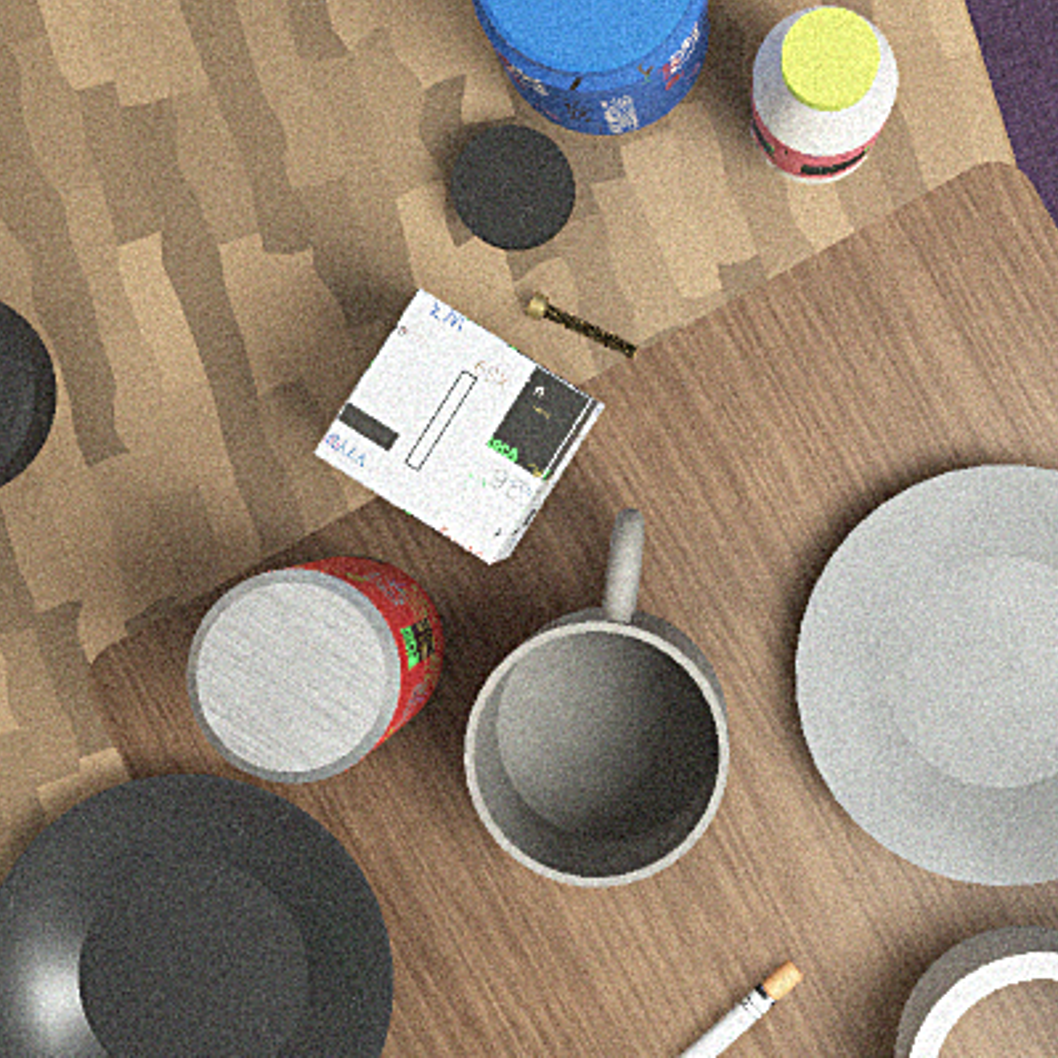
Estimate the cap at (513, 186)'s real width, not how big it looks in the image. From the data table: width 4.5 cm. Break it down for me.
Real size = 4.5 cm (as stated)
So the width is 4.5 cm.
